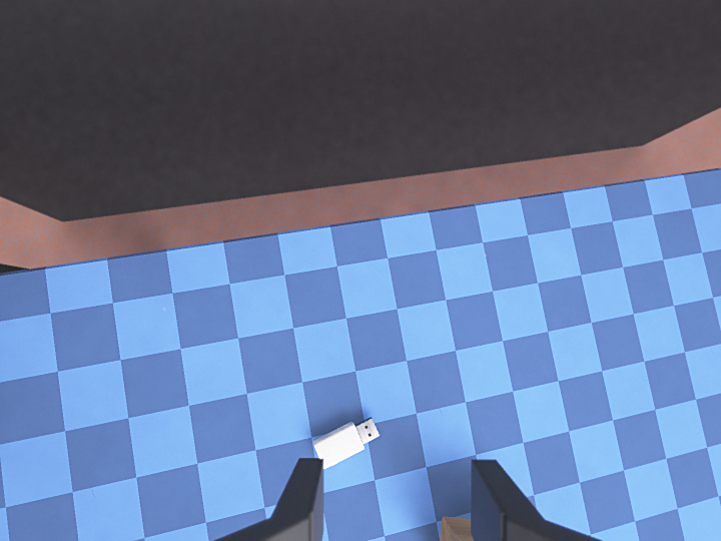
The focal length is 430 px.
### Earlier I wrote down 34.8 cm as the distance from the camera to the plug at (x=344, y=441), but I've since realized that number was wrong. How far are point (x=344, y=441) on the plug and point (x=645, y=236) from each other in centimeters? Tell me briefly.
The vector from point (x=344, y=441) on the plug to point (x=645, y=236) has a length of 26.7 cm.

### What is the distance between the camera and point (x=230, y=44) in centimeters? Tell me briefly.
The depth of point (x=230, y=44) is 53.4 cm.

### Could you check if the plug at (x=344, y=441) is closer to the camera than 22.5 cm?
no

